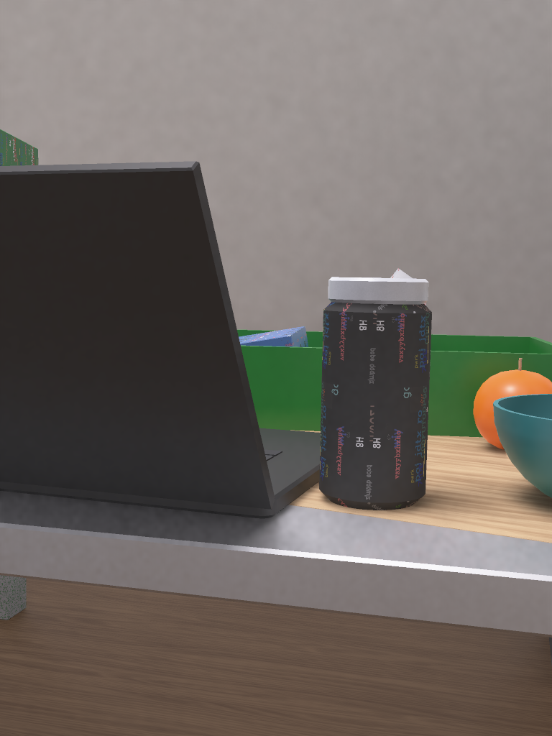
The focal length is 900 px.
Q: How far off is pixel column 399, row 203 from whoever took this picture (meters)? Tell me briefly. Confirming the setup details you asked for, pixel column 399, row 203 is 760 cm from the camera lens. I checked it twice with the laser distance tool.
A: From what you told me, 7.6 meters.
